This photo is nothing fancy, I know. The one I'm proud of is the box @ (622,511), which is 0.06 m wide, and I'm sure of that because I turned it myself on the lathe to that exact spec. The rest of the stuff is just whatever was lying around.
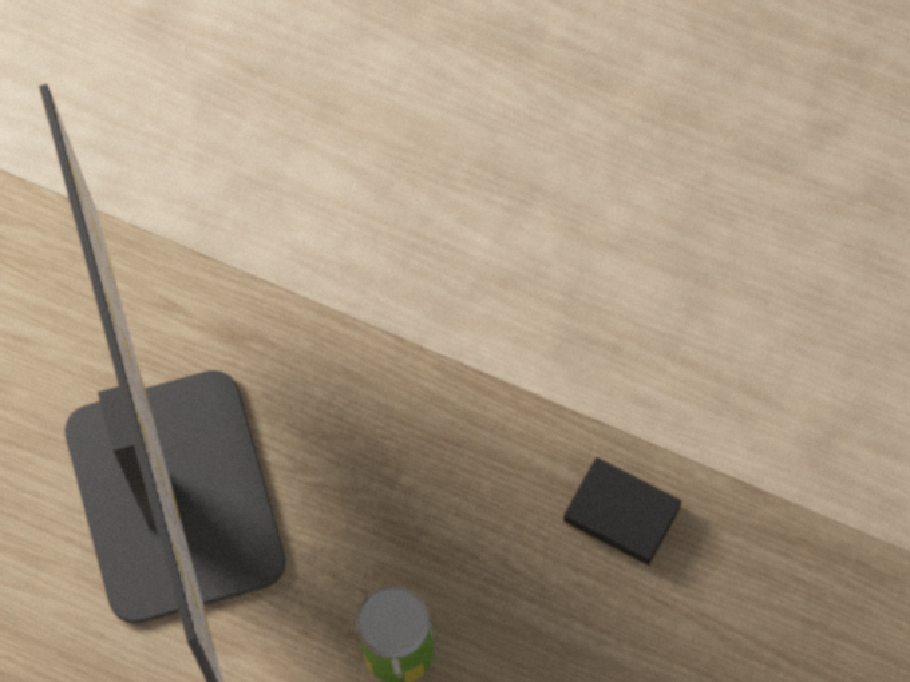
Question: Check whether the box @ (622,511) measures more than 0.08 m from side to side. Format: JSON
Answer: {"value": false}

